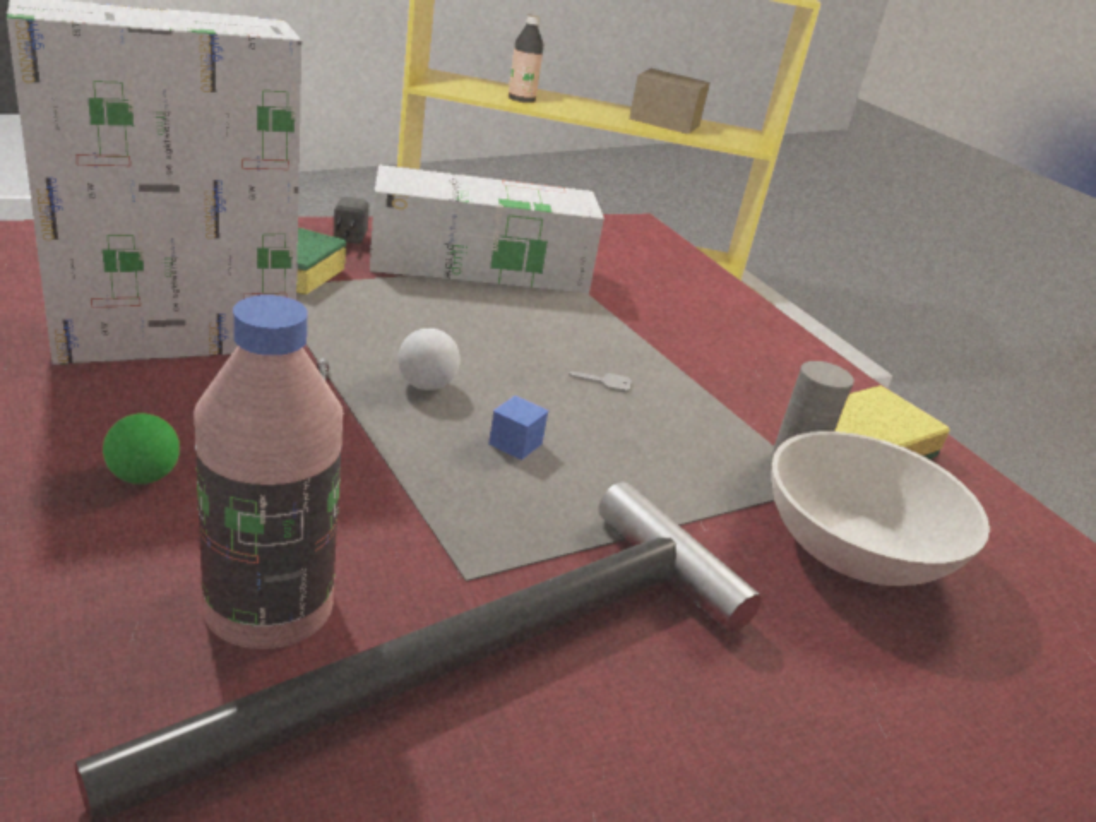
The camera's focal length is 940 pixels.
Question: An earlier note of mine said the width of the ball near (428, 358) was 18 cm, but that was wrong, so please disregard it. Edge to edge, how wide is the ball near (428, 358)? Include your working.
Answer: Depth ≈ 65.7 cm
Opposite edges: (407, 337), (449, 379)
Size in pixels = √((449 − 407)² + (379 − 337)²) = 59 px
Actual size = depth × size in pixels / focal length = 65.7 × 59 / 940 = 4.1 cm
